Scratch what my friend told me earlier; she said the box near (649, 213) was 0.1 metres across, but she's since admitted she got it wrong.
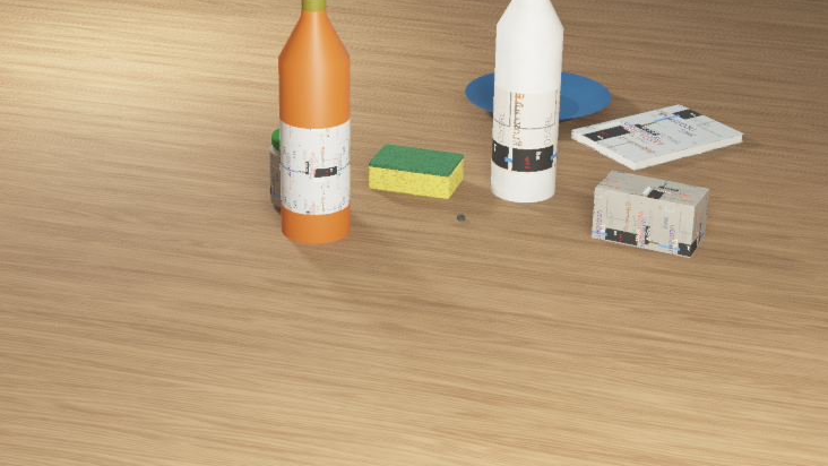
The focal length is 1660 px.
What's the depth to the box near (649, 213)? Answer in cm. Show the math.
Actual size ≈ 9.0 cm
Endpoints: (643, 248), (656, 179)
Apparent size = √((656 − 643)² + (248 − 179)²) = 70 px
Distance = focal length × actual size ÷ apparent size = 1660 × 9.0 ÷ 70 = 213.4 cm
